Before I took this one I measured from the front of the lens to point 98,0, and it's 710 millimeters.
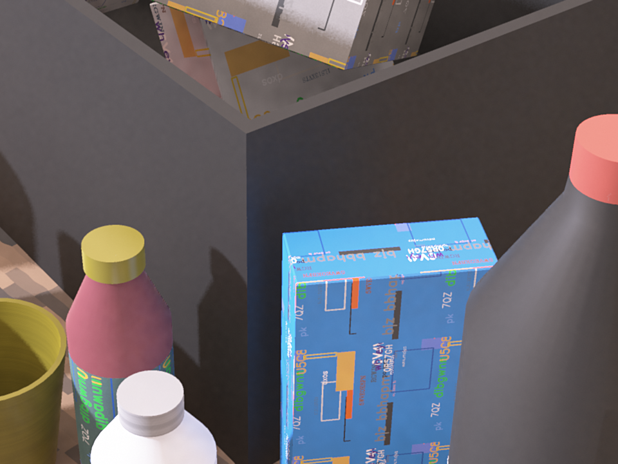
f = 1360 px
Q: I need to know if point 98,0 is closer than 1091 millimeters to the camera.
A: yes
